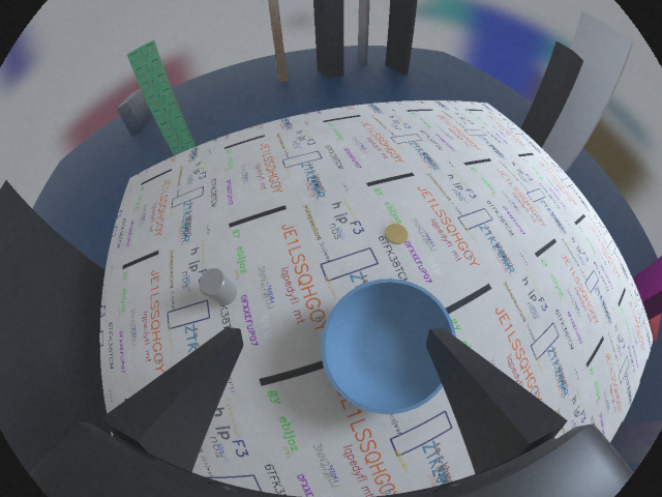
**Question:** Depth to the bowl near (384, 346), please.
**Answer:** The camera is separated from the bowl near (384, 346) by 17.6cm.

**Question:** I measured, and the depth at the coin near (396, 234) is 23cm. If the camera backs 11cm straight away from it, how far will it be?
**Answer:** Going by the figure you gave, it's 34cm.

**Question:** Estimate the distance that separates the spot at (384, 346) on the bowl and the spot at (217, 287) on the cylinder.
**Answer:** Straight-line distance, the spot at (384, 346) on the bowl to the spot at (217, 287) on the cylinder: 14.3cm.

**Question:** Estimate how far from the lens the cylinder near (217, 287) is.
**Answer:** Along the camera's viewing axis, the cylinder near (217, 287) is 17.5cm out.

